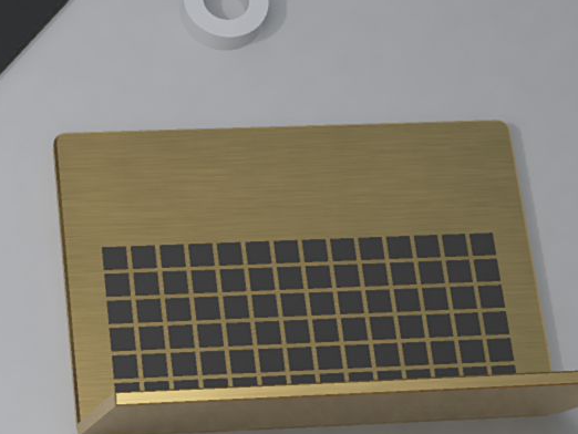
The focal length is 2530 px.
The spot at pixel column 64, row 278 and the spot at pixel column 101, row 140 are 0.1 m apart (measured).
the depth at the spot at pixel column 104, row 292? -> The depth is 1.59 m.
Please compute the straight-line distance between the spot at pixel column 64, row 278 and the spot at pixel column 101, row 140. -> The answer is 0.1 m.
